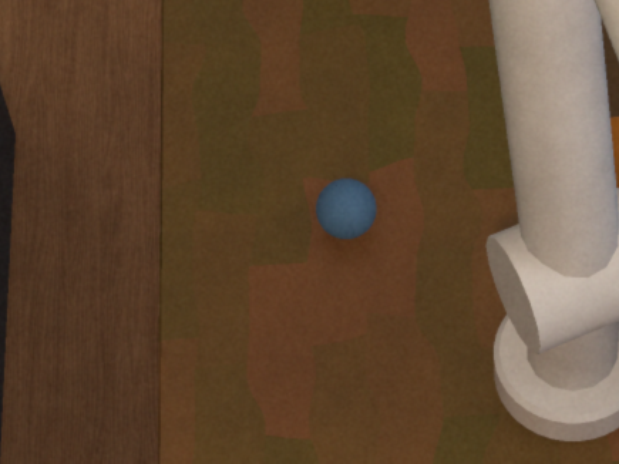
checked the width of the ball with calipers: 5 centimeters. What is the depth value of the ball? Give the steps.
True size = 5.0 cm (given)
Opposite edges: (316, 208), (376, 208)
Size in pixels = 376 − 316 = 60 px
Focal length ≈ 2440 px
Depth = focal length × true size / size in pixels = 2440 × 5.0 / 60 = 203.3 cm
